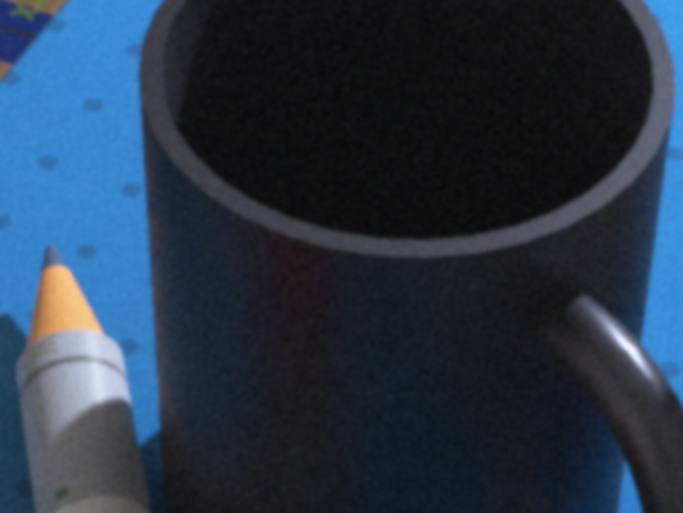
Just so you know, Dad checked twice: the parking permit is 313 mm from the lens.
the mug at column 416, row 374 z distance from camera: 351 mm
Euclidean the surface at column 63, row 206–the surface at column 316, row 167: 71 mm
